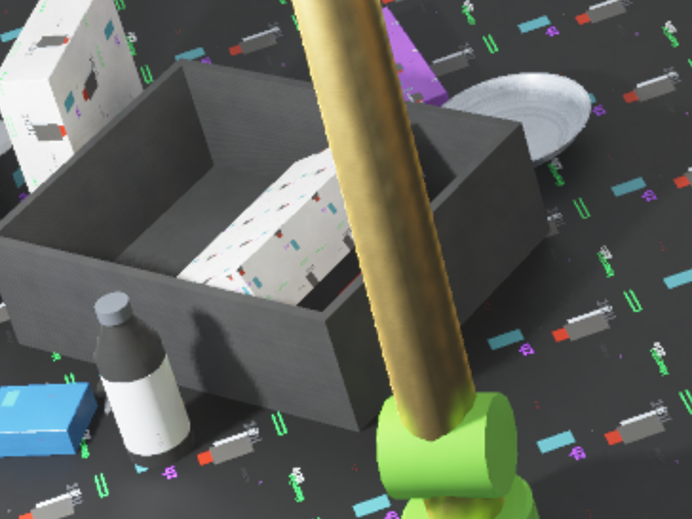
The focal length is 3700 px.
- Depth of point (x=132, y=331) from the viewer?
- Its depth is about 312 cm.
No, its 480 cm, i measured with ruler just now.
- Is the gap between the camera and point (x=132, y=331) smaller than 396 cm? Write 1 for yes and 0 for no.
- 0
